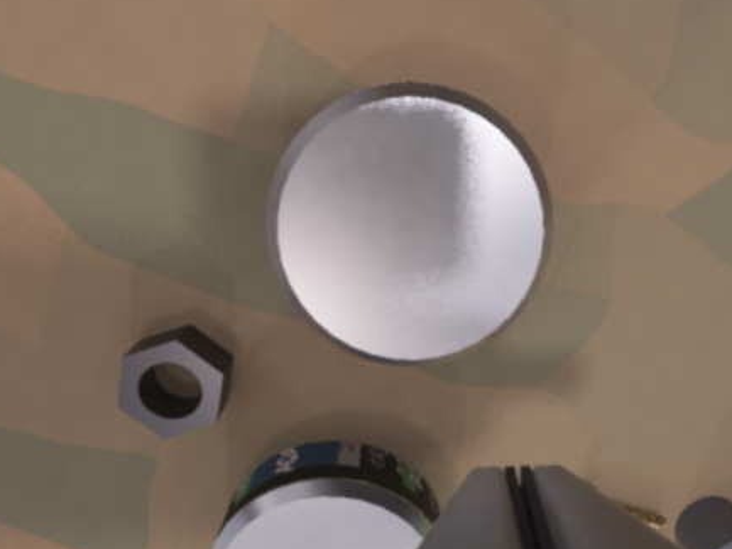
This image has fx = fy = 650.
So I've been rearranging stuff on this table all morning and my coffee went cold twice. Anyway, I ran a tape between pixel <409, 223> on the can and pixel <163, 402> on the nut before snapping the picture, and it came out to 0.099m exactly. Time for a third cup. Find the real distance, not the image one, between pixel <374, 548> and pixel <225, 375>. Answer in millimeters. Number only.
69
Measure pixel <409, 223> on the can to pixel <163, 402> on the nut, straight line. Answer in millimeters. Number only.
99
